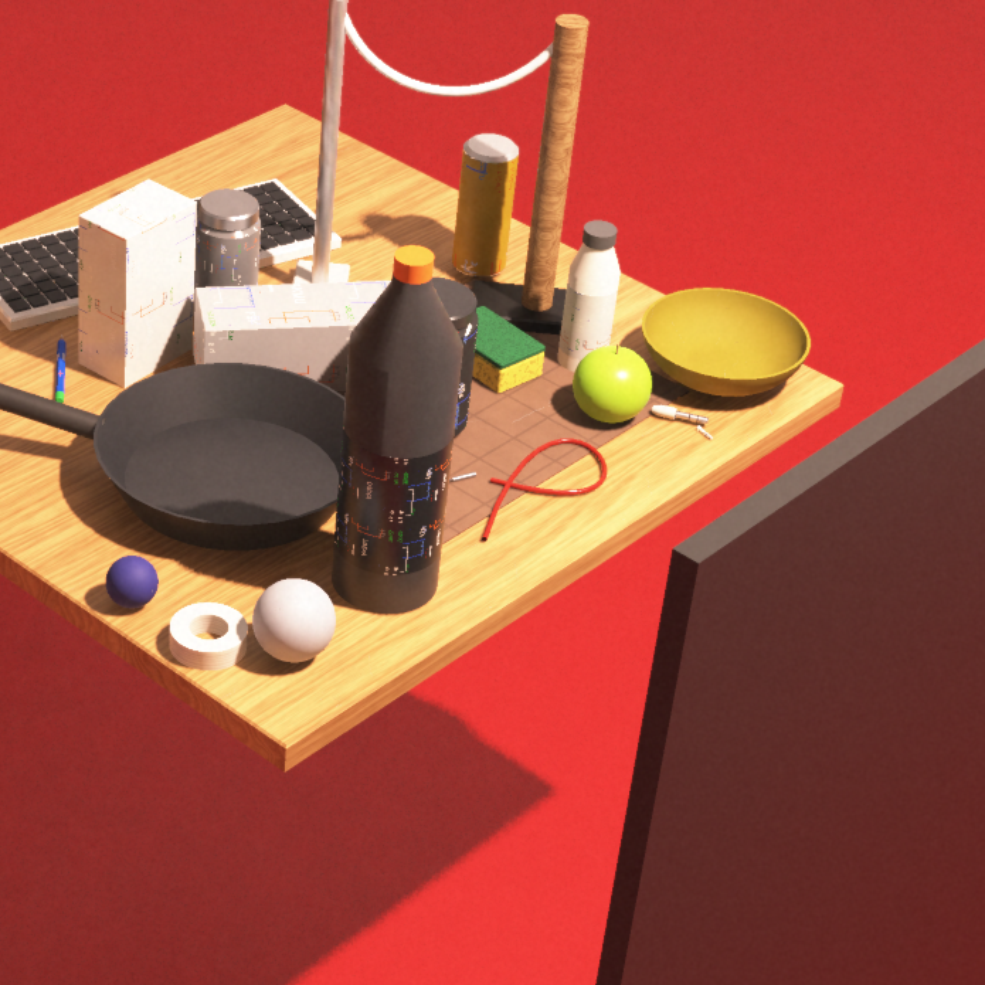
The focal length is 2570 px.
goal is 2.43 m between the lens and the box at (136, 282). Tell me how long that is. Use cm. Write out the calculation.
Depth ≈ 231.6 cm
Endpoints: (137, 186), (137, 380)
Span in the image = 380 − 186 = 194 px
True span = depth × span in the image / focal length = 231.6 × 194 / 2570 = 17.5 cm
